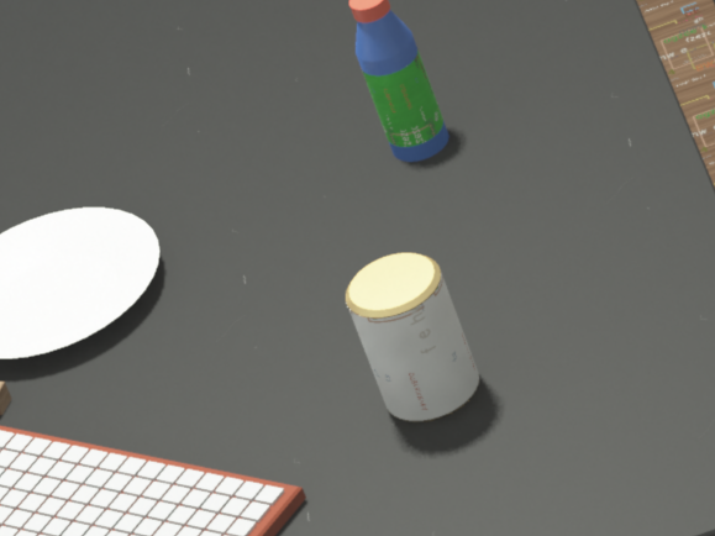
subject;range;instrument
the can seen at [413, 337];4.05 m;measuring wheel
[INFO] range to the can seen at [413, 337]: 4.05 m
